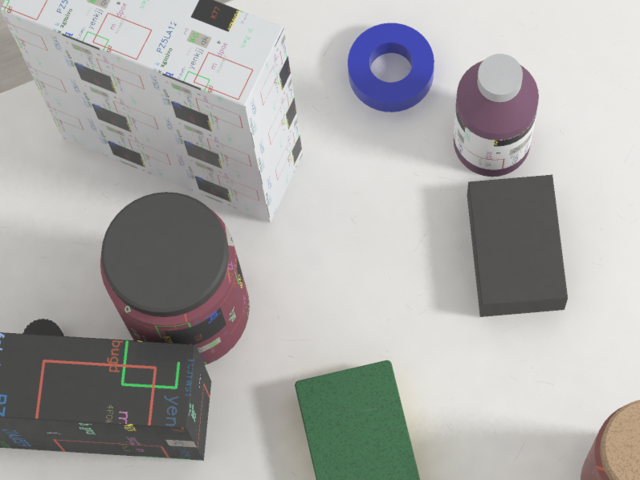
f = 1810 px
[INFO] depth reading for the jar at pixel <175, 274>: 116 cm
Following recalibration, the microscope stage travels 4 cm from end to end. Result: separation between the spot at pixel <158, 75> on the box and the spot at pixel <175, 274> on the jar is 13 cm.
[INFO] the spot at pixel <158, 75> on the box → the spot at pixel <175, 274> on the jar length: 13 cm
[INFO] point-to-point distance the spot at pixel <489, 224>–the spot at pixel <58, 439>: 33 cm
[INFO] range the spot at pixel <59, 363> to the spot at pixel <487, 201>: 32 cm
